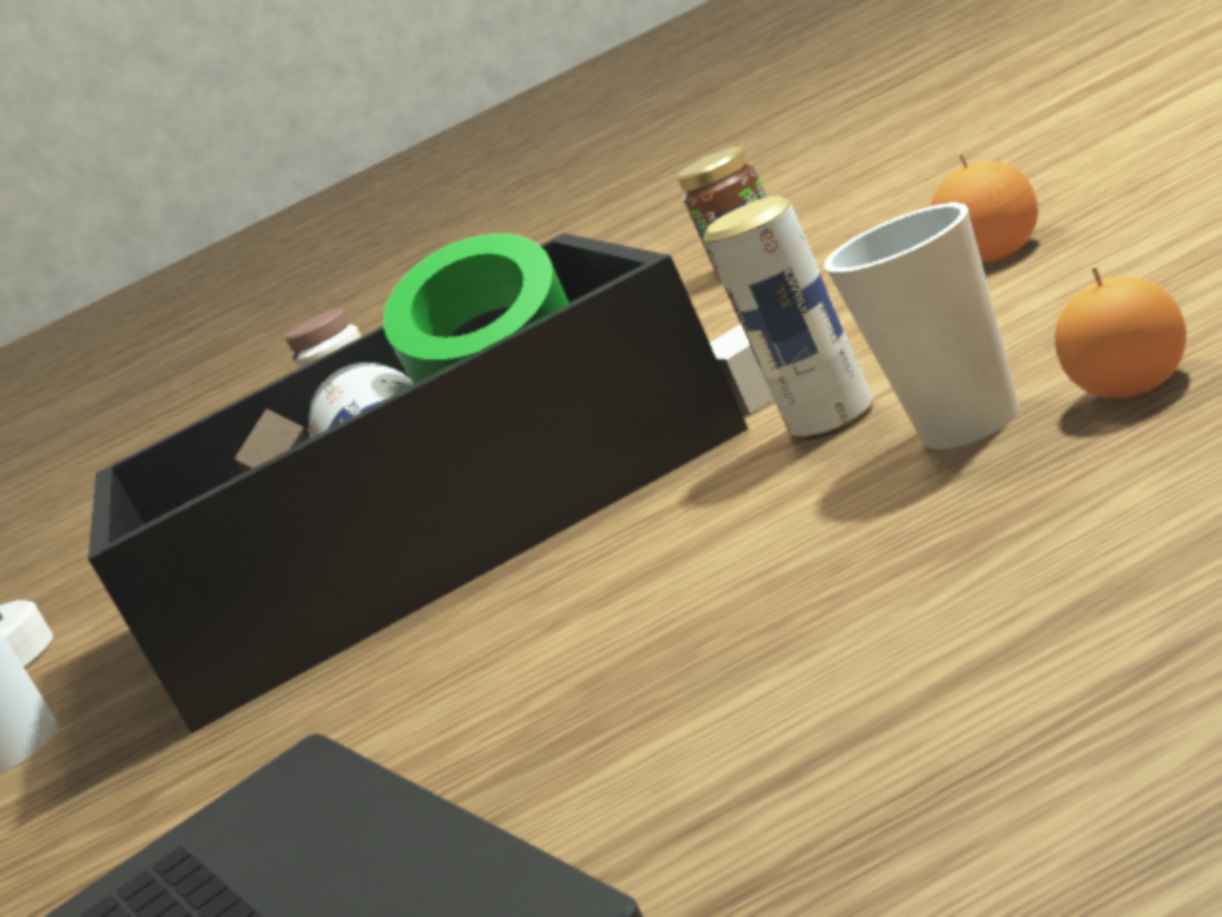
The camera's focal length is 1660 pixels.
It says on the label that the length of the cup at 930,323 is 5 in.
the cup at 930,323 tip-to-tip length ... 5 in
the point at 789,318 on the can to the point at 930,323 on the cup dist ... 5 in
